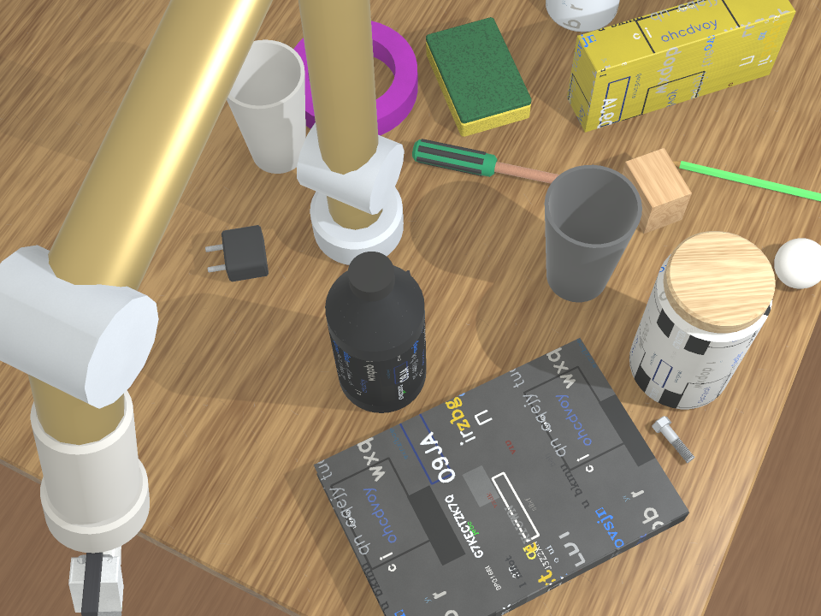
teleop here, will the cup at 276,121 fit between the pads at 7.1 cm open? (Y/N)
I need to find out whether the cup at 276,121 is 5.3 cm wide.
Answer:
Y
